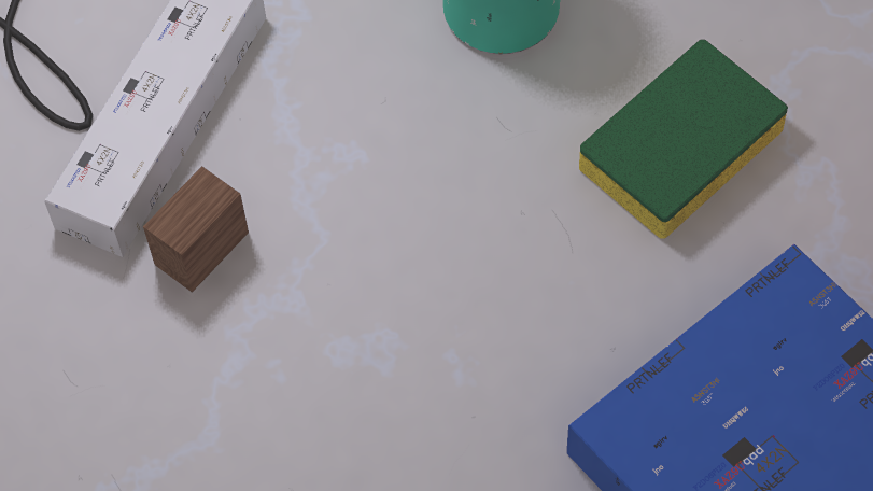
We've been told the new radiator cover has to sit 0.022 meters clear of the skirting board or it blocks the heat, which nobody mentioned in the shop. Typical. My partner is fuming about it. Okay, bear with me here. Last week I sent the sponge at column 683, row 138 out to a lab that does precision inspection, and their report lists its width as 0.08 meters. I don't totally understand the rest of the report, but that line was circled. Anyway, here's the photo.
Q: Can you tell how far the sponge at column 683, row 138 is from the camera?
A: 1.41 meters
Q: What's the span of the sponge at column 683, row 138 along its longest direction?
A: 0.12 meters
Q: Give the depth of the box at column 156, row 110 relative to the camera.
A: 1.42 meters
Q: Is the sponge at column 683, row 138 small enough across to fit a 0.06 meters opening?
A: No
